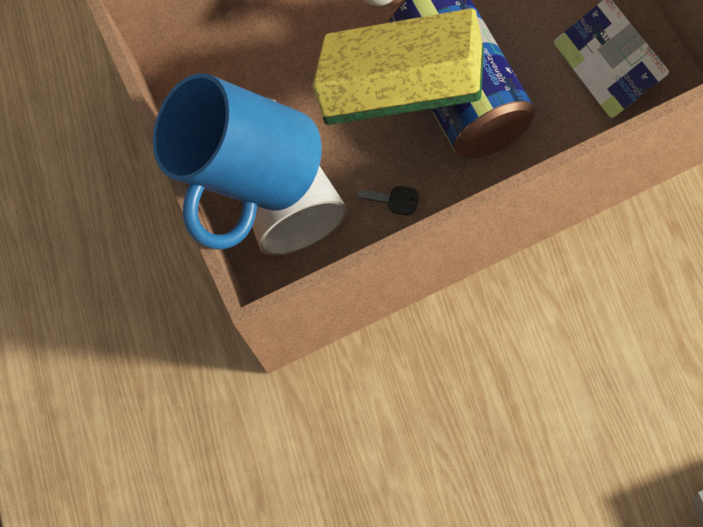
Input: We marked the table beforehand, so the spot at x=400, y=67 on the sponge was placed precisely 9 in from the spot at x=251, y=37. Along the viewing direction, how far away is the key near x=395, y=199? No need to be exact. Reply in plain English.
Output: The range from the camera to the key near x=395, y=199 is 46 in.
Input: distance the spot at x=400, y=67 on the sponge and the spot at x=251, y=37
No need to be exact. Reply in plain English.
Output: From the spot at x=400, y=67 on the sponge to the spot at x=251, y=37 it is 9 in.
